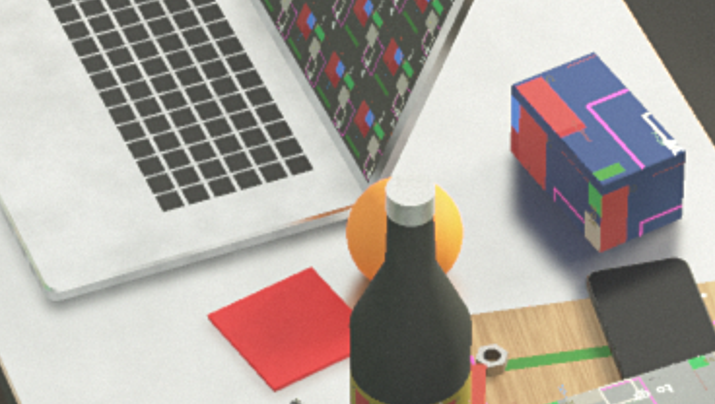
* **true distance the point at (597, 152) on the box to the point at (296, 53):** 0.26 metres.
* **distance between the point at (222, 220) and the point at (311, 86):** 0.14 metres.
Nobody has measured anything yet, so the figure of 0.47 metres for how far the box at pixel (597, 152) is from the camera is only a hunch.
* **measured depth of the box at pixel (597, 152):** 3.31 metres.
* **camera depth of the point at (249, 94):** 3.43 metres.
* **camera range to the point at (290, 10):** 3.45 metres.
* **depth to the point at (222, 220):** 3.34 metres.
